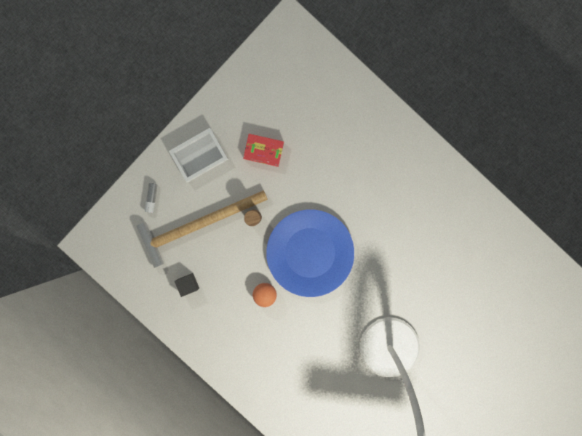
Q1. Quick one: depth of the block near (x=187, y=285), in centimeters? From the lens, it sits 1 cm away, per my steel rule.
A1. That 1 cm doesn't fit this picture. I'd estimate 146.2 cm.

